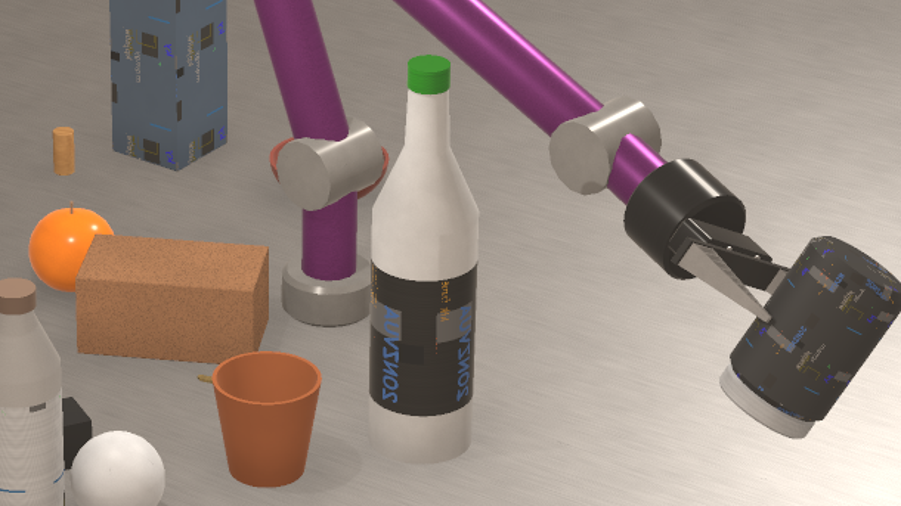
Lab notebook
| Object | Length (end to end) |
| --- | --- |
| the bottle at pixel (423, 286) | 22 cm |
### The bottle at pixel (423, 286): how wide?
5 cm wide.

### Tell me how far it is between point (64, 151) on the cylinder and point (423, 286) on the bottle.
I get 41 cm.

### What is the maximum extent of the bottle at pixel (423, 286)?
22 cm.

